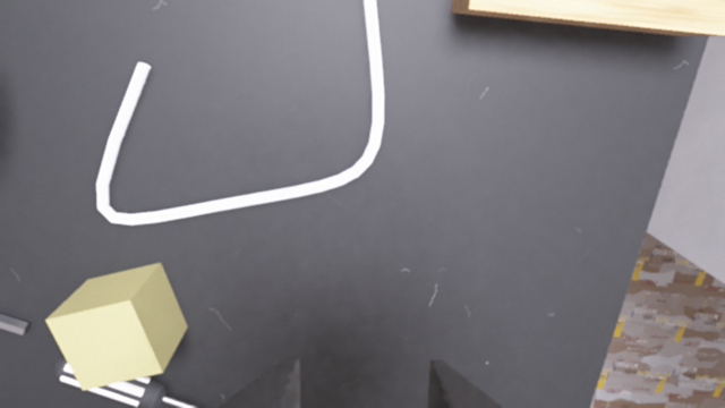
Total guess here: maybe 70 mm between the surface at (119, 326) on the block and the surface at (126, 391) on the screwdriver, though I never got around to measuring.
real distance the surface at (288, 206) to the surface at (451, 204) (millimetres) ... 75
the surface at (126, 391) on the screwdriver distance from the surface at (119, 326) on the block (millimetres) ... 58
